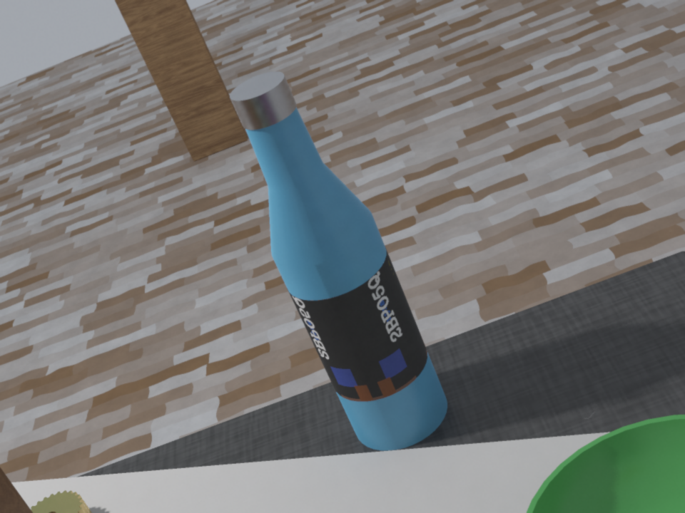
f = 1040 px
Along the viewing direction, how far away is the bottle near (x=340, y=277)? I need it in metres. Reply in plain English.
About 0.556 metres.

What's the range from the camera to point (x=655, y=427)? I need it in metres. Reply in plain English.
Roughly 0.511 metres from the viewpoint.

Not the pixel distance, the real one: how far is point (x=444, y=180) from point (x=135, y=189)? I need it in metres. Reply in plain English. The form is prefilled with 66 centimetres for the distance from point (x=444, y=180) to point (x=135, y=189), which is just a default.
Approximately 1.117 metres.

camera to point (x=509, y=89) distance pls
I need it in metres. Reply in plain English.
About 2.887 metres.

